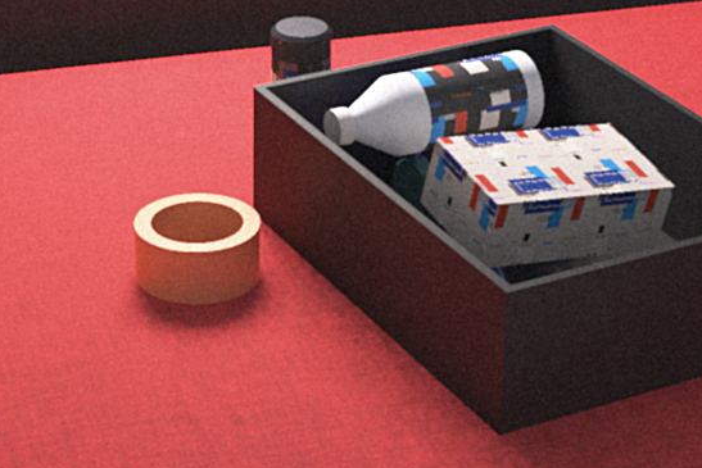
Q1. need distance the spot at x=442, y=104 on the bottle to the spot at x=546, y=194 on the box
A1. ~0.17m

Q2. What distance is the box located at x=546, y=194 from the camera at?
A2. ~1.75m

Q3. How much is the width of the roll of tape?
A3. ~0.1m

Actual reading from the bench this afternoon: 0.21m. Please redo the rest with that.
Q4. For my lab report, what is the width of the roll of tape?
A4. 0.21m

